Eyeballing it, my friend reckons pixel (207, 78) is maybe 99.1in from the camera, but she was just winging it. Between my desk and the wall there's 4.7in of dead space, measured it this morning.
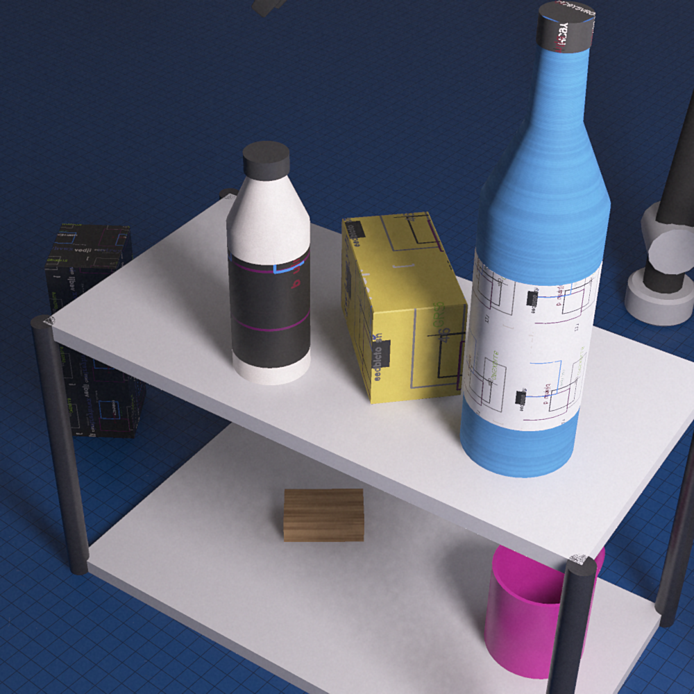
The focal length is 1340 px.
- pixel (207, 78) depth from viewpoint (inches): 75.3
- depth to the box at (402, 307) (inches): 34.6
